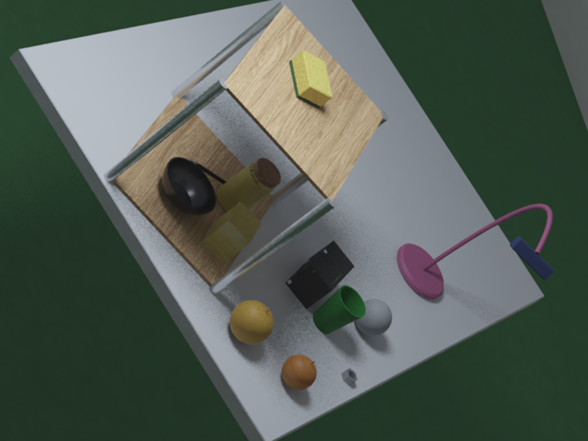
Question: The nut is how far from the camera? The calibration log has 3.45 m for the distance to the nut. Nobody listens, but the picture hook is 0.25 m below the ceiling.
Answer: 3.45 m

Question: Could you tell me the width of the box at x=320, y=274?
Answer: ~0.06 m

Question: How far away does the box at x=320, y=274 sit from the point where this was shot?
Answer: ~3.46 m

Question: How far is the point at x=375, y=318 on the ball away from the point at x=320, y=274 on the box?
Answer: ~0.14 m

